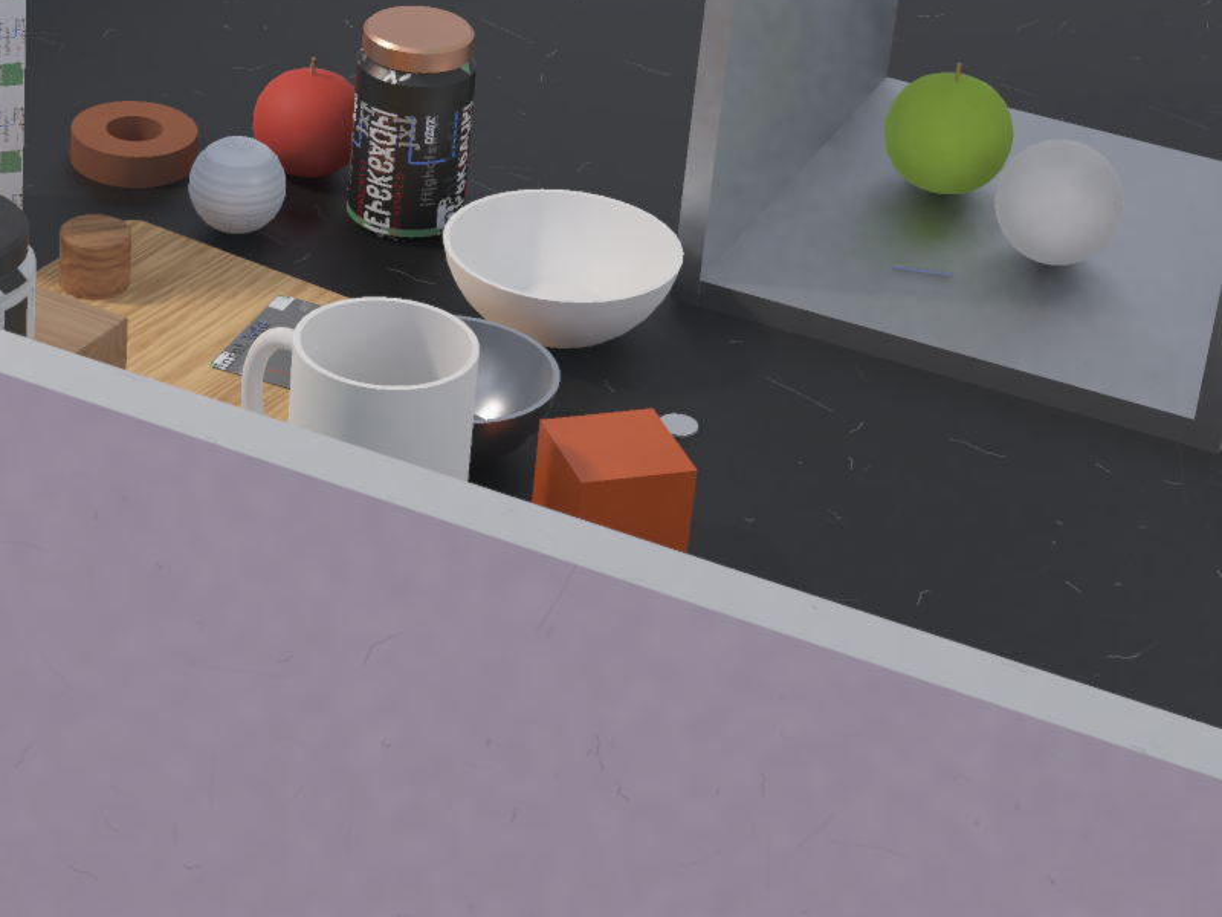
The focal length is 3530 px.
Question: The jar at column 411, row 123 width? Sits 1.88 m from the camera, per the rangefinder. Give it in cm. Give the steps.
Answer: Distance from the camera = 188.0 cm (as stated)
Edges: (354, 119), (469, 127)
Apparent size = √((469 − 354)² + (127 − 119)²) = 115 px
Real size = distance from the camera × apparent size / focal length = 188.0 × 115 / 3530 = 6.1 cm
